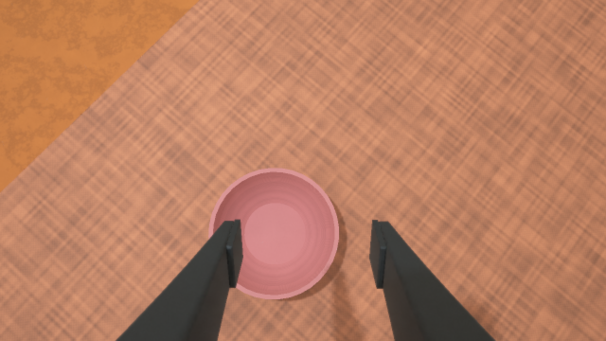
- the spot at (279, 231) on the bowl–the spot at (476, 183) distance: 0.166 metres
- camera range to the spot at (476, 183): 0.331 metres
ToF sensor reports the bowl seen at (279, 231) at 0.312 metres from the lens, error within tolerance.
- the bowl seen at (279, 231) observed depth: 0.312 metres
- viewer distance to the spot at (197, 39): 0.343 metres
